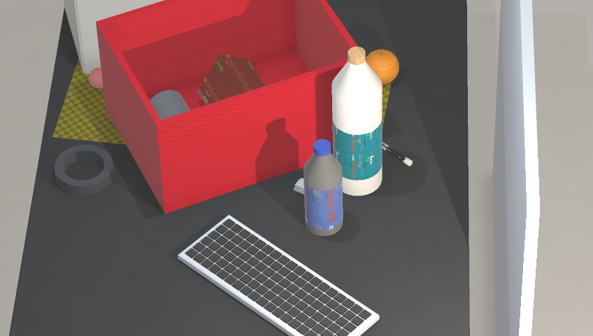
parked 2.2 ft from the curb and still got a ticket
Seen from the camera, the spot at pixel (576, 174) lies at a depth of 17.5 ft.
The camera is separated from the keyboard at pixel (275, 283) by 13.5 ft.
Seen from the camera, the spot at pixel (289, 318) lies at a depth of 13.4 ft.
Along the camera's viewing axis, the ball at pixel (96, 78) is 14.7 ft out.
